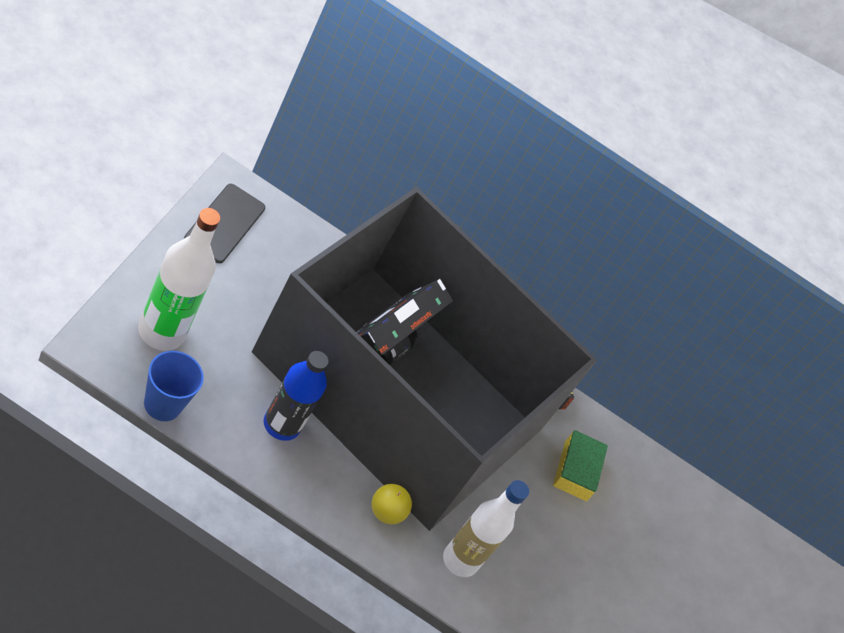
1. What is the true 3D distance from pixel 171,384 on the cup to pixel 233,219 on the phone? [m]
0.36
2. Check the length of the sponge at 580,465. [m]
0.1
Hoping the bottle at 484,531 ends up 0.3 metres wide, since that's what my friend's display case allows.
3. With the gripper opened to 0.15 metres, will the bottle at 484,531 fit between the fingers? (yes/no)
Yes.
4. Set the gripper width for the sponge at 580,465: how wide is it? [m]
0.07
